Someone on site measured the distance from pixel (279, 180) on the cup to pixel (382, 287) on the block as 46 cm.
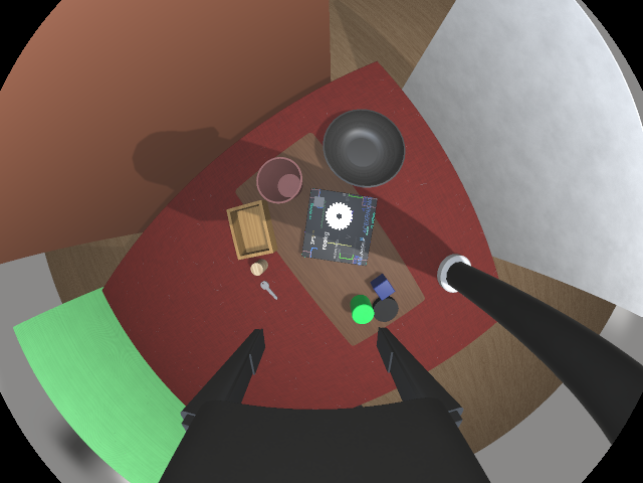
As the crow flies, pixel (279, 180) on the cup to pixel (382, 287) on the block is 46 cm.
